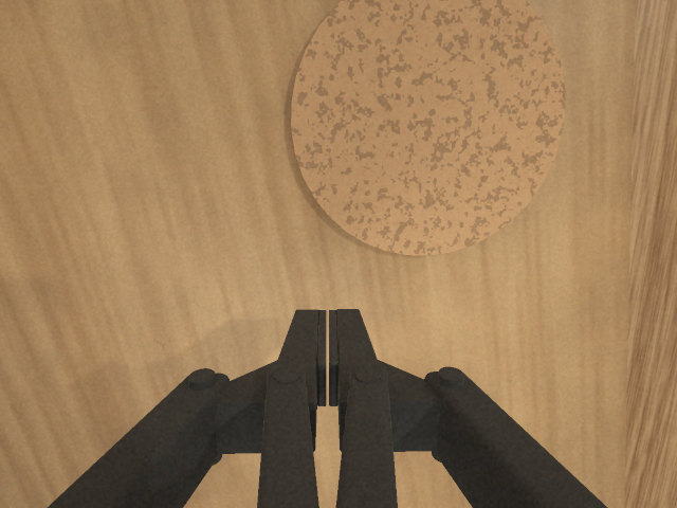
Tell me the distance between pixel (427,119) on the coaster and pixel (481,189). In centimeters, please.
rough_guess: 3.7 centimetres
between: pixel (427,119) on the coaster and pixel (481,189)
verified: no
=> 3 centimetres
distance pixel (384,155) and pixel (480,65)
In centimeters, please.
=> 4 centimetres
